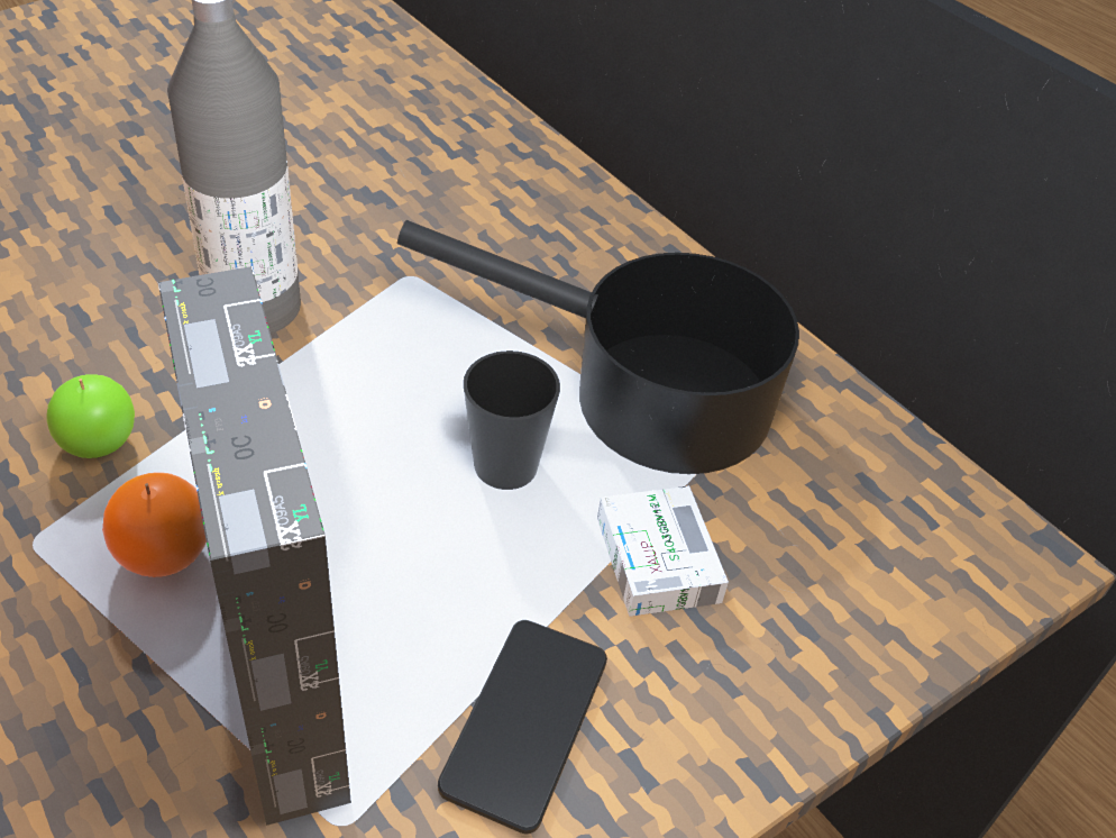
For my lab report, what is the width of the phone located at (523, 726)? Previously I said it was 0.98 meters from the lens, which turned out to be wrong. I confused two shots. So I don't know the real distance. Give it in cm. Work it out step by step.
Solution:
Distance from the camera: about 82.1 cm
Opposite edges: (475, 703), (573, 745)
Apparent span = sqrt((573 - 475)^2 + (745 - 703)^2) = 107 px
Focal length: about 1210 px
Physical span = distance from the camera * apparent span / focal length = 82.1 * 107 / 1210 = 7.3 cm
